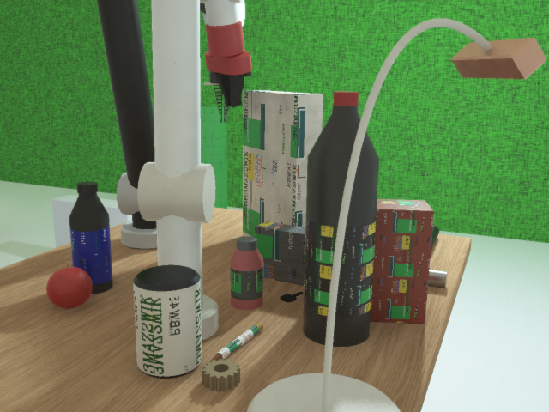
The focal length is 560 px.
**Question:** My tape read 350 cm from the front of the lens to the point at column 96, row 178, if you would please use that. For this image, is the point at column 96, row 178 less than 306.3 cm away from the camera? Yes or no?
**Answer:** no

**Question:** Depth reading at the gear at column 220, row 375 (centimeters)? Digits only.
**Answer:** 43.7

